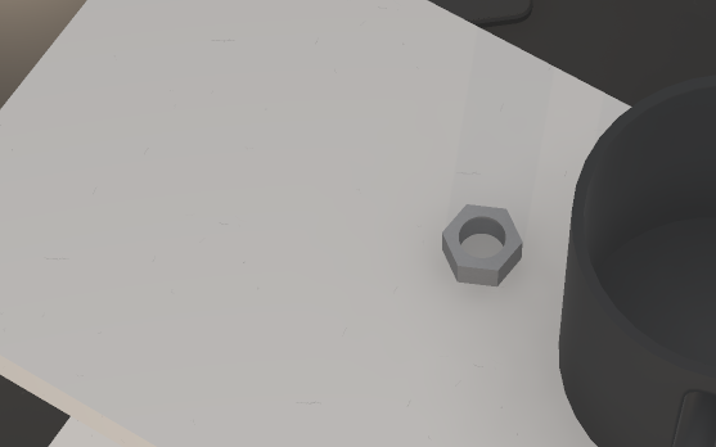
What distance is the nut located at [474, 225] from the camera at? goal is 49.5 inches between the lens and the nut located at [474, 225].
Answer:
29.6 inches.
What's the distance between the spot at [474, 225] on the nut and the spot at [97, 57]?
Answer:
4.8 inches.
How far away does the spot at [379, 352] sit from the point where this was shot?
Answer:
29.2 inches.
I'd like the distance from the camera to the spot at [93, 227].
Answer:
30 inches.
